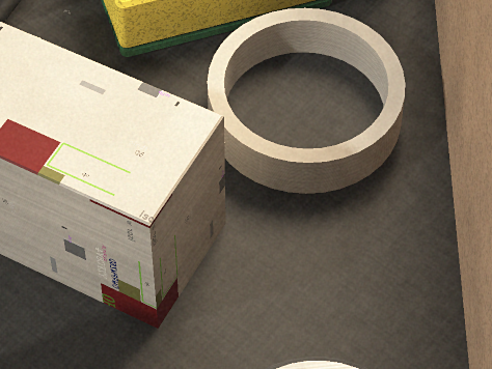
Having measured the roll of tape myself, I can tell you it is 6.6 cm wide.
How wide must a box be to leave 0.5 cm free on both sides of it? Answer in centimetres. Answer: 7.6 cm
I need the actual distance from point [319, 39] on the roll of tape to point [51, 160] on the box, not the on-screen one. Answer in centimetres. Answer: approximately 13.4 cm
